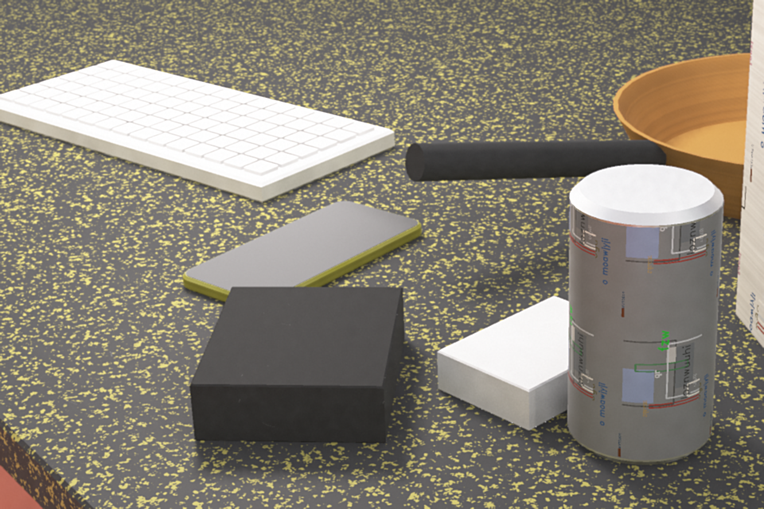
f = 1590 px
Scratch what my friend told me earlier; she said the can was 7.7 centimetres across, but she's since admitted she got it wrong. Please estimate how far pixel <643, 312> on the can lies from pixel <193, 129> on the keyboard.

approximately 51 centimetres

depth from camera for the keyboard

approximately 111 centimetres

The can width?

approximately 6.5 centimetres

